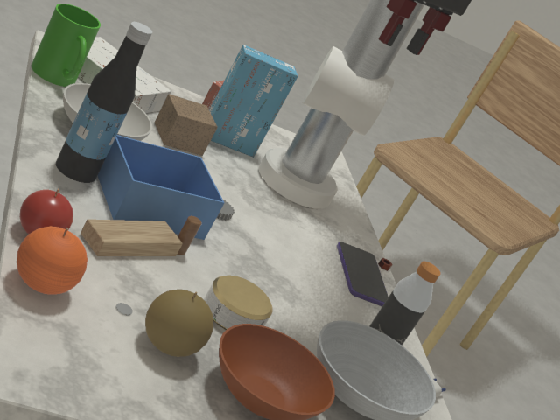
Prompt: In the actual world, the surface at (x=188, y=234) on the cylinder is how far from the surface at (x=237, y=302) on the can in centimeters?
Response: 13.5cm

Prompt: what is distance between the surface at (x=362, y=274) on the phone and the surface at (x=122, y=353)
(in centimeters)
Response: 53.1cm

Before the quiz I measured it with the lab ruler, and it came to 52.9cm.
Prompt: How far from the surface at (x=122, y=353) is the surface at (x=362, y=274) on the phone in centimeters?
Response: 52.9cm

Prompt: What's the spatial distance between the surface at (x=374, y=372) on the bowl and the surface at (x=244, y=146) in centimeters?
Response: 54.8cm

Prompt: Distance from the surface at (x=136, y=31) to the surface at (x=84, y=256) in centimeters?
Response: 33.4cm

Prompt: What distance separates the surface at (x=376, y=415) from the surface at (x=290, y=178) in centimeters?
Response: 55cm

